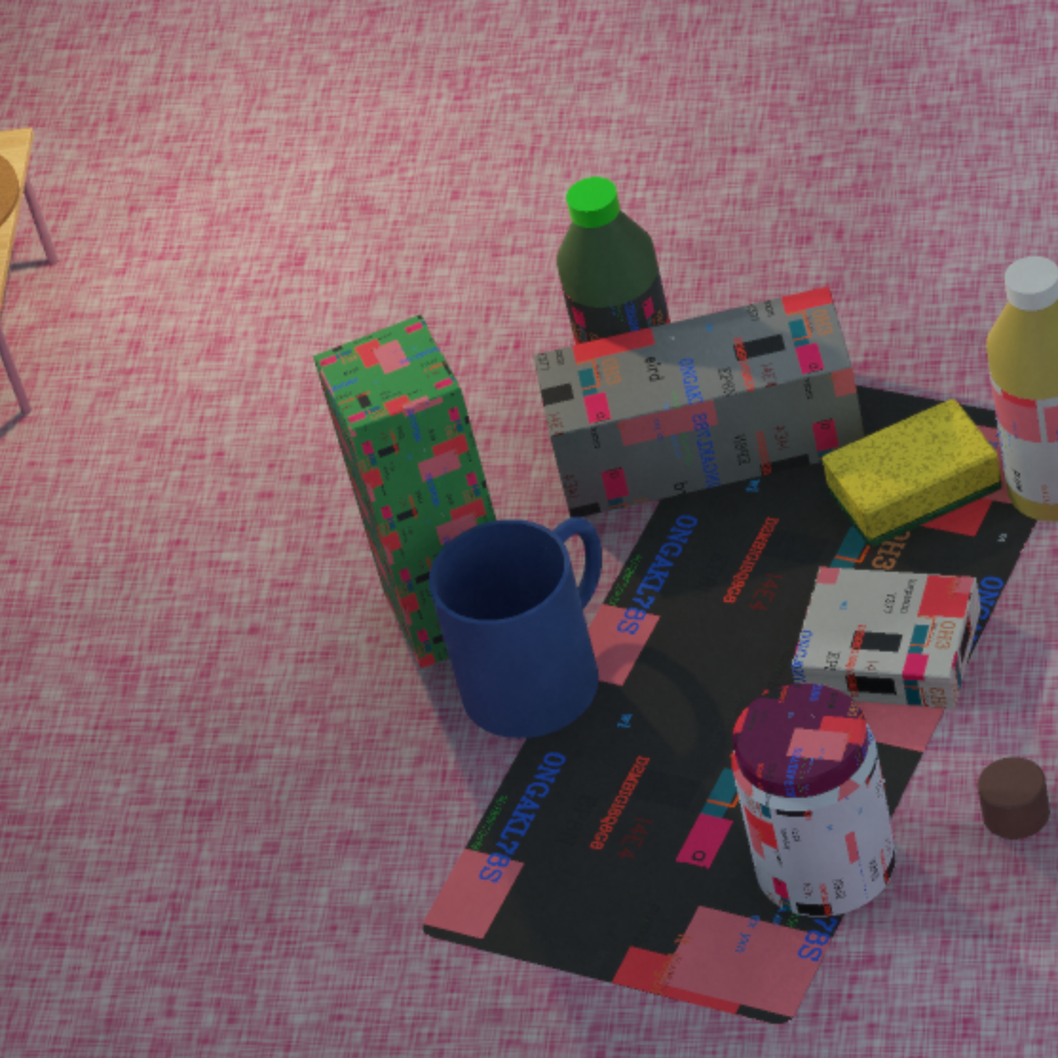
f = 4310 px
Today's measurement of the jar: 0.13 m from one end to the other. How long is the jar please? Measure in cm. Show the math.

Real size = 13.0 cm (from the question)
Answer: 13.0 cm
